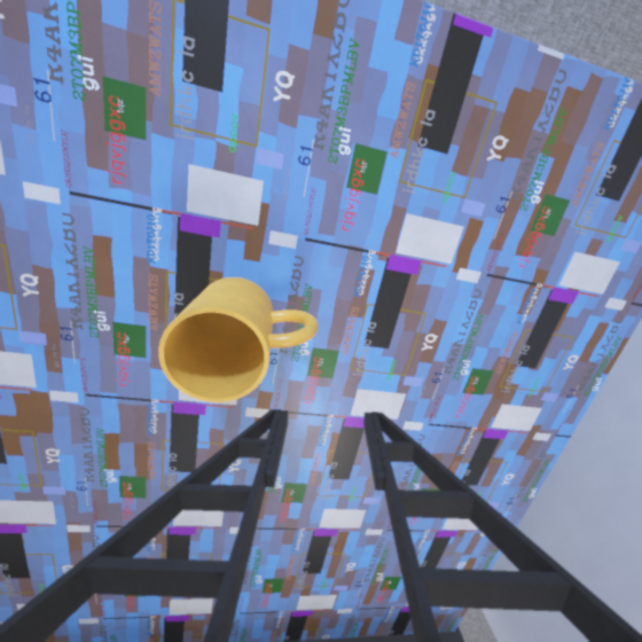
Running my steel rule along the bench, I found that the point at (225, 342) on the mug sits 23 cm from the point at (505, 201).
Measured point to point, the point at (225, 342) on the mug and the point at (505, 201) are 23 cm apart.
